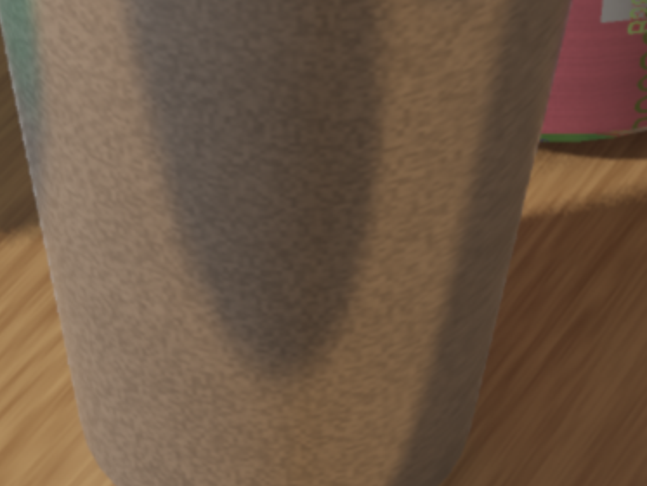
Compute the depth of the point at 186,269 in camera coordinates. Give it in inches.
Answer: approx. 11.4 inches
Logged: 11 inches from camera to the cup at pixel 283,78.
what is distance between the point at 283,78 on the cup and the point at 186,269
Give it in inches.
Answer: approx. 1.2 inches
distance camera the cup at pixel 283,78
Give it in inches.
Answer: 11 inches
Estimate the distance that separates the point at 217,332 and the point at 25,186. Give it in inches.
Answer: approx. 3.2 inches
